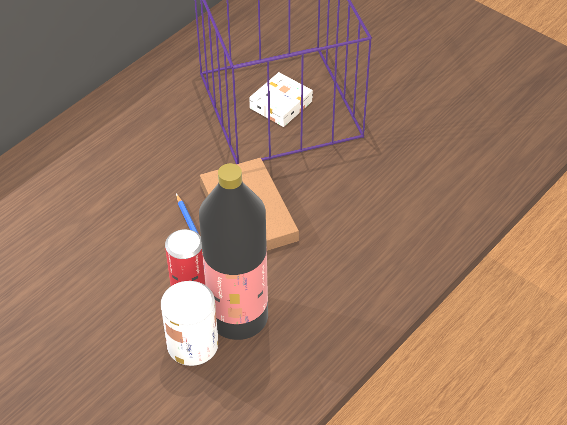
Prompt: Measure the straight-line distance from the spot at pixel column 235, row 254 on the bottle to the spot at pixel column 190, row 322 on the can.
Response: 0.12 meters

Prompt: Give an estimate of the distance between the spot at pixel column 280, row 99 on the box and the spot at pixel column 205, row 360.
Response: 0.53 meters

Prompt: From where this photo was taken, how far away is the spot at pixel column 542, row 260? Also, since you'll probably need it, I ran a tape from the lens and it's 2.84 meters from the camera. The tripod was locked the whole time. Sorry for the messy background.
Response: 2.84 meters

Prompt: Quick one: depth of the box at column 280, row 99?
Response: 1.86 meters

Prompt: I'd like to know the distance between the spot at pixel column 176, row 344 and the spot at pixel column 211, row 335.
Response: 0.05 meters

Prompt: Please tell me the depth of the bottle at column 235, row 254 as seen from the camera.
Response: 1.42 meters

